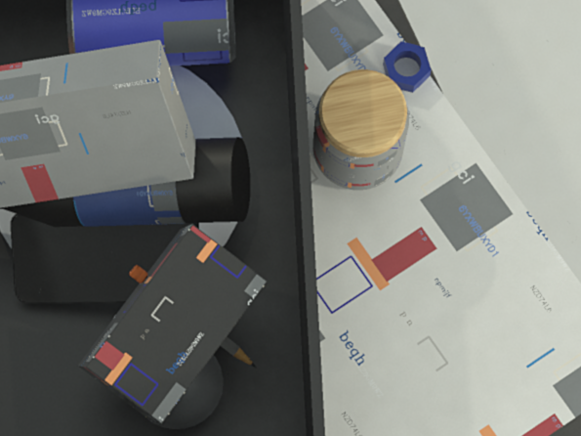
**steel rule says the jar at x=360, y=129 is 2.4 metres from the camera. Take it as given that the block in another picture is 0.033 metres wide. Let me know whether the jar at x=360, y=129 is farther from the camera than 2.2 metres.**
Yes

